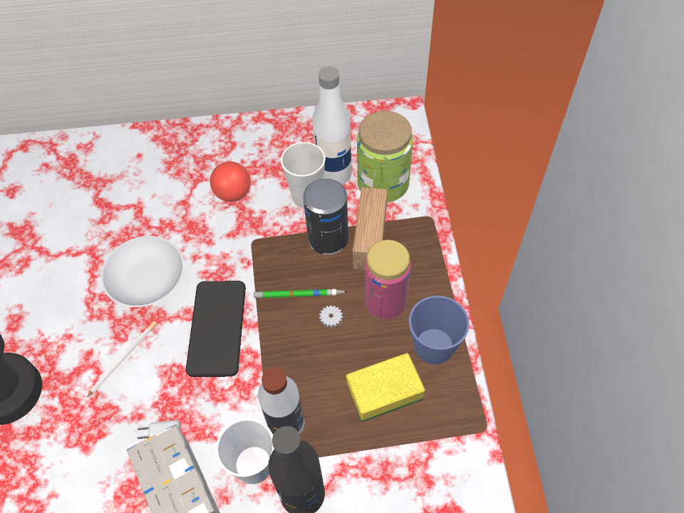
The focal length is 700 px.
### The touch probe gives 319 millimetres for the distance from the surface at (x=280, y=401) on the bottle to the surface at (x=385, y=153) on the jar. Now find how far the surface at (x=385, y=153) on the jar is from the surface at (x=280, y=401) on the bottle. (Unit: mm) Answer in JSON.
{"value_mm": 319}

